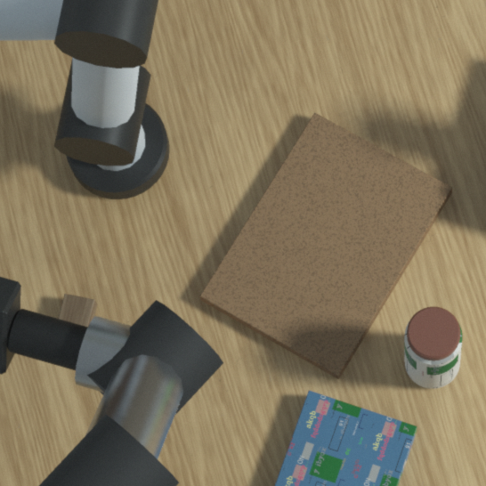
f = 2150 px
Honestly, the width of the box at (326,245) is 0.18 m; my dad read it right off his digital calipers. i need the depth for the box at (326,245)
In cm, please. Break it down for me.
Physical size = 18.0 cm (from the question)
Edges: (258, 202), (394, 285)
Size in pixels = sqrt((394 - 258)**2 + (285 - 202)**2) = 159 px
Depth = focal length * physical size / size in pixels = 2150 * 18.0 / 159 = 243.4 cm
